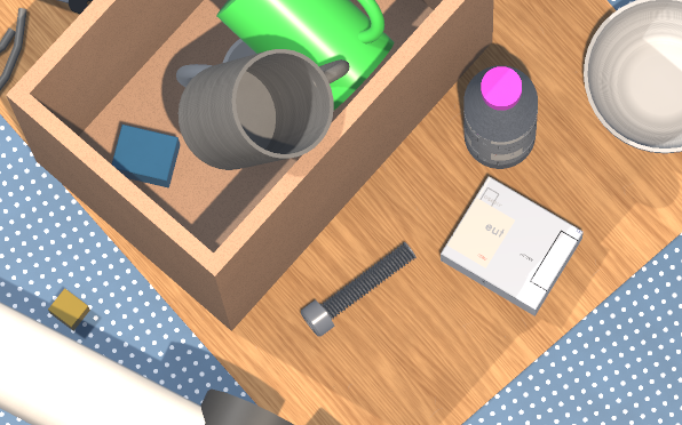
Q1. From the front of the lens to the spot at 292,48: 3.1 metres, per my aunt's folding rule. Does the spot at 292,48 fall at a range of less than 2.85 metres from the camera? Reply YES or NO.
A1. NO.

